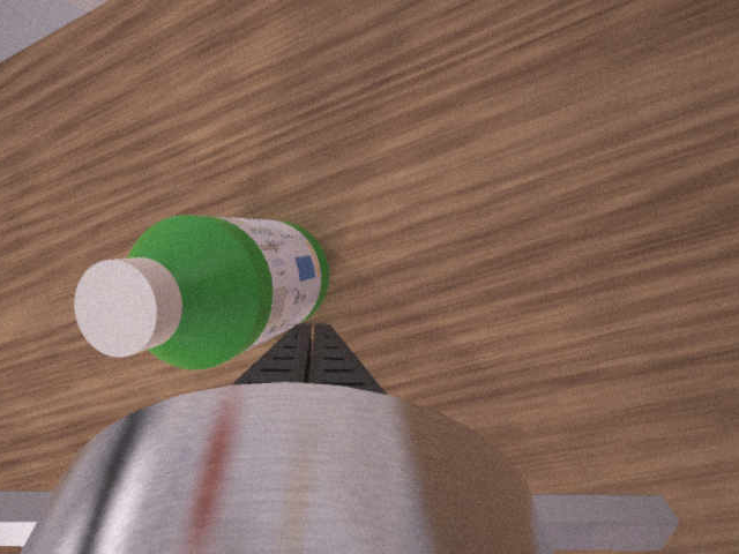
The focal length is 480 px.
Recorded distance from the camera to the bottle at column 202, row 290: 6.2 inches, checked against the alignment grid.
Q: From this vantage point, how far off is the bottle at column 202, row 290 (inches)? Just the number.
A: 6.2
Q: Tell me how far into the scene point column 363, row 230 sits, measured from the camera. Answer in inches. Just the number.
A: 10
